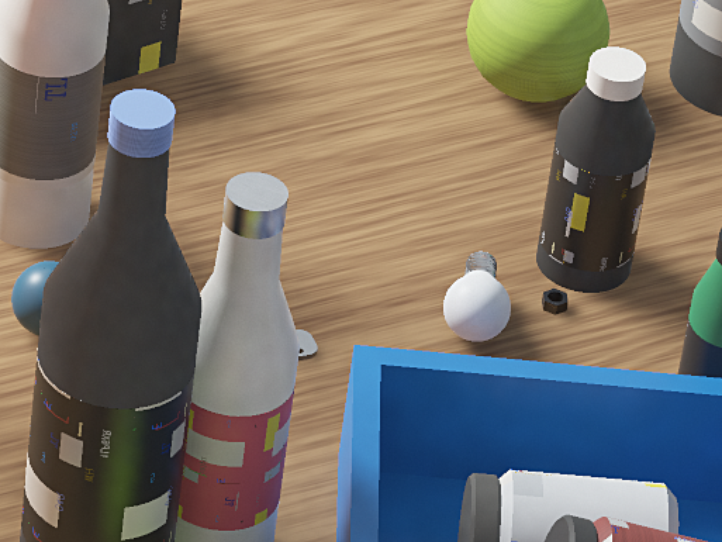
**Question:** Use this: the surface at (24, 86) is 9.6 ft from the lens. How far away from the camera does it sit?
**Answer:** 9.6 ft.

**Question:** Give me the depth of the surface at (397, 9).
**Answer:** Around 10.5 ft.

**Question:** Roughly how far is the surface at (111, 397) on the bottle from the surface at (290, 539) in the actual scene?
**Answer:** Around 0.7 ft.

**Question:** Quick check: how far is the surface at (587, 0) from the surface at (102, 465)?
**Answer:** Around 1.8 ft.

